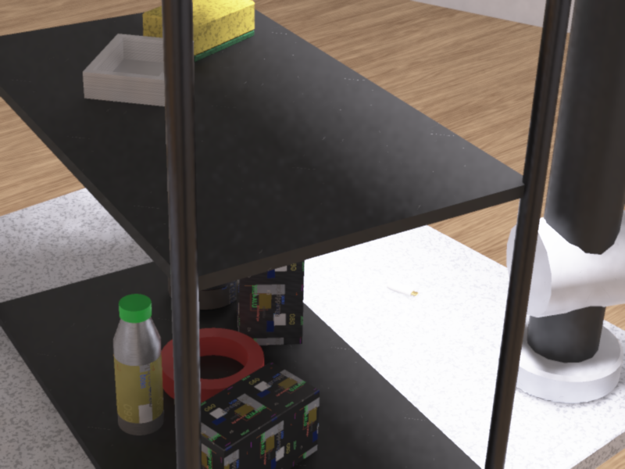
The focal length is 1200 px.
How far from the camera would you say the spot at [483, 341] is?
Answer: Around 135.6 cm.
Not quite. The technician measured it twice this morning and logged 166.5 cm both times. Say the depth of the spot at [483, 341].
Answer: 166.5 cm.
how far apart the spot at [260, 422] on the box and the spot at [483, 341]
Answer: Around 45.1 cm.
